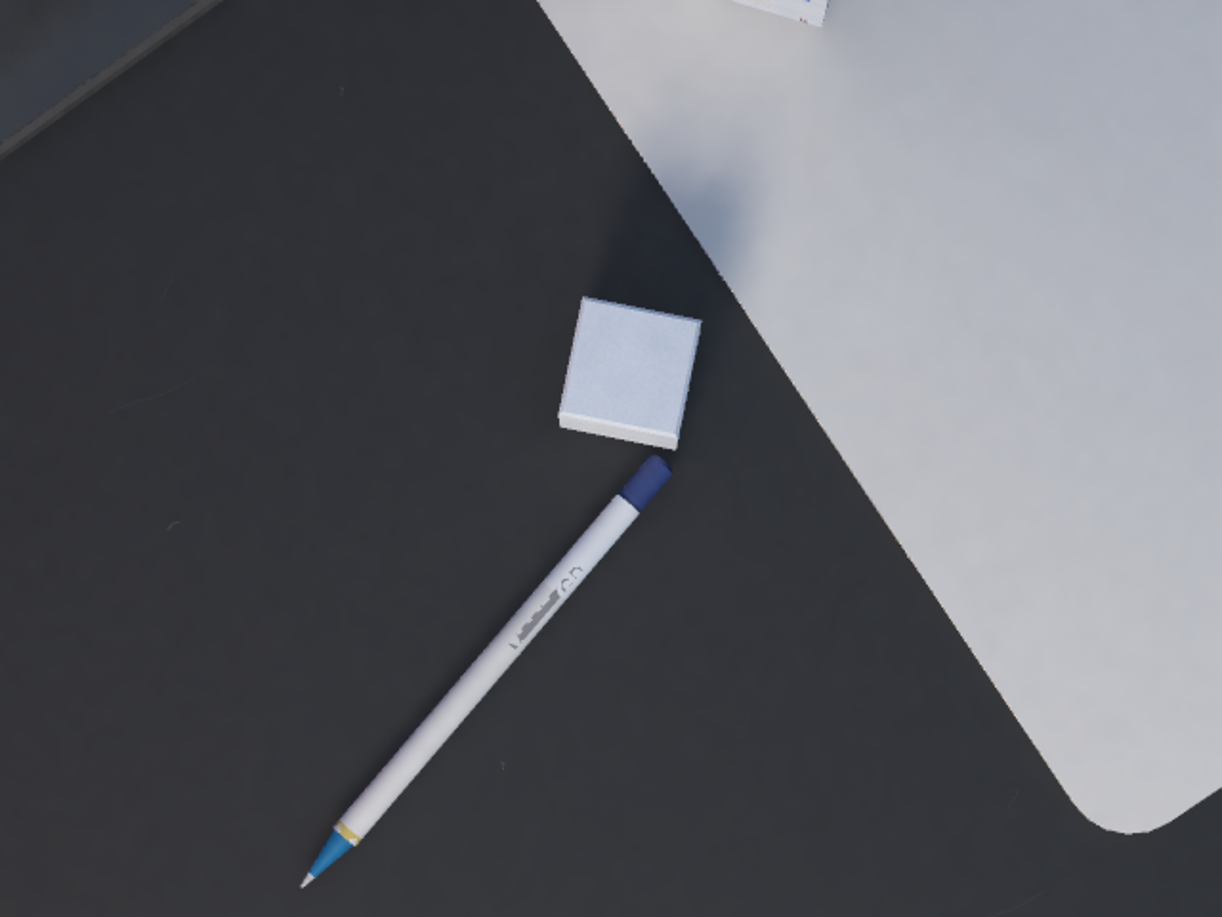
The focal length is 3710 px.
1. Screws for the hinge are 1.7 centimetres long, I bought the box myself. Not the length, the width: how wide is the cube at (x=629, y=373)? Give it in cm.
2.9 centimetres.
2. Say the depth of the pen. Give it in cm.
88.1 centimetres.
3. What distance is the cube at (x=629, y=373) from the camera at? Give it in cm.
86.6 centimetres.
